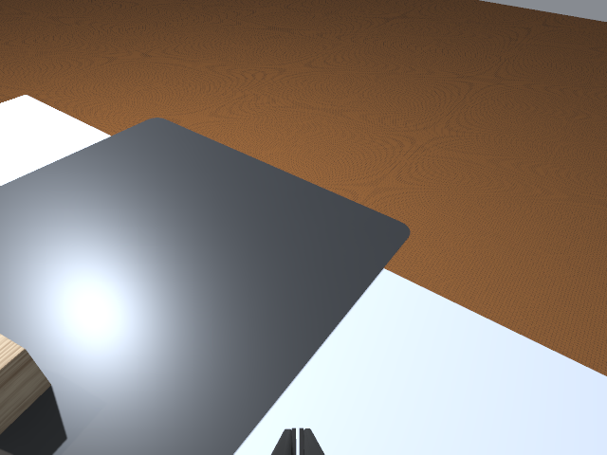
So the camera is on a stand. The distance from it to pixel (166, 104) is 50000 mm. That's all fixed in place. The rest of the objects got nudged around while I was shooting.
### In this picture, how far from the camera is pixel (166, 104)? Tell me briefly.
Roughly 2128 mm. The 50000 mm figure must have the wrong number or unit.

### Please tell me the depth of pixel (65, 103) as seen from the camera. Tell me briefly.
Depth: 2110 mm.

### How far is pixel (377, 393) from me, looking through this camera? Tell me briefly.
I'd estimate 215 mm.

